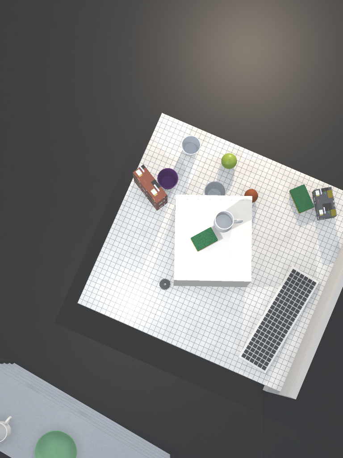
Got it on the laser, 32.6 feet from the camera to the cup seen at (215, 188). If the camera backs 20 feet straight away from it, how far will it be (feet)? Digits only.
52.6
